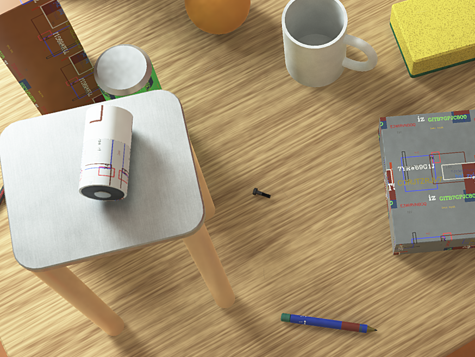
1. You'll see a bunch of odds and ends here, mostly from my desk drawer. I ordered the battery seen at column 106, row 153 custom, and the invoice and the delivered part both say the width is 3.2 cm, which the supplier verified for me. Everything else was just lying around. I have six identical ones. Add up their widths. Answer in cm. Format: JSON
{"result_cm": 19.2}
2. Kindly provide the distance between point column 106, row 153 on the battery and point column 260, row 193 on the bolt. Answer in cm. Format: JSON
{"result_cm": 29.1}
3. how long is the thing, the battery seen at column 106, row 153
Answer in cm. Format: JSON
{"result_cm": 6.7}
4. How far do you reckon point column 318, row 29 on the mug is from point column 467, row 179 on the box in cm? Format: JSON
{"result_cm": 23.5}
